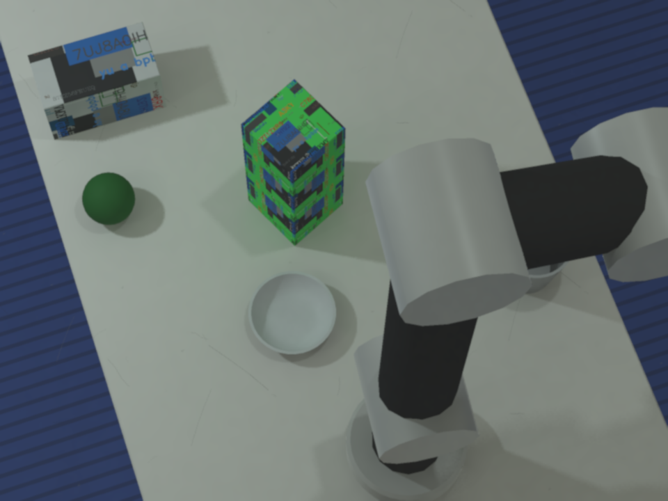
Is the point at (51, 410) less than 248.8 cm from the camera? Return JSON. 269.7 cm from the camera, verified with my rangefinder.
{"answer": false}
